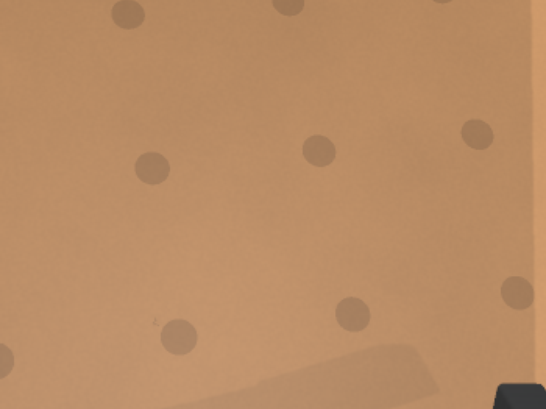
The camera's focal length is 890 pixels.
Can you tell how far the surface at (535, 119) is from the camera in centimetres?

~17.4cm.

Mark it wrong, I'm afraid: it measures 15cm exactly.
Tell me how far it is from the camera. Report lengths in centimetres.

15cm.

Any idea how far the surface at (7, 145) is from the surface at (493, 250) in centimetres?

~7.5cm.

